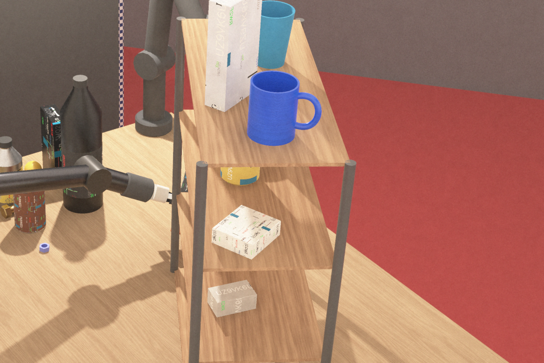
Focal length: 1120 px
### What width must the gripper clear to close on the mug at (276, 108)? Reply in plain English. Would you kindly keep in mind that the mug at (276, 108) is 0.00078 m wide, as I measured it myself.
0.00078 m can't be right. It looks like about 0.11 m.

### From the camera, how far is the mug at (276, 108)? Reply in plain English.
Somewhere near 1.62 m.

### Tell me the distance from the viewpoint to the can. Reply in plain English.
The can sits about 2.35 m away.

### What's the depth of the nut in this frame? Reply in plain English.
It's roughly 2.33 m from the lens.

